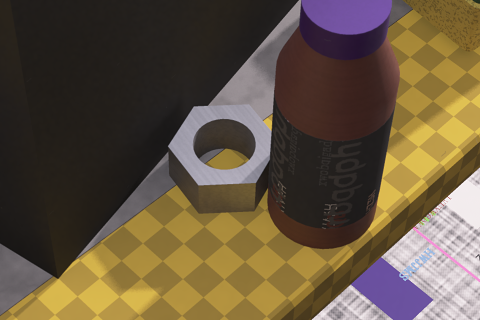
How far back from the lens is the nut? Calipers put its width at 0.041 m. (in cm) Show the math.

Actual span = 4.1 cm (your figure)
Edge pixels: (168, 161), (269, 157)
Span in pixels = √((269 - 168)² + (161 - 157)²) = 101 px
Focal length ≈ 1380 px
Depth = focal length × actual span / span in pixels = 1380 × 4.1 / 101 = 56.0 cm
